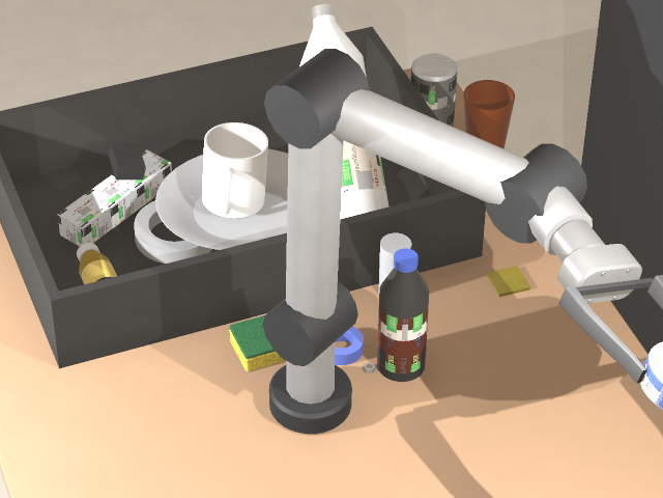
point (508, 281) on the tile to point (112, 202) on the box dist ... 0.55 m
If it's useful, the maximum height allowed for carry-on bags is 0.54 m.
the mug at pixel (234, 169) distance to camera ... 2.56 m
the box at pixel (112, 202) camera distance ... 2.64 m
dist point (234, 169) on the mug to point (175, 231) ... 0.11 m
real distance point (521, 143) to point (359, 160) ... 1.4 m
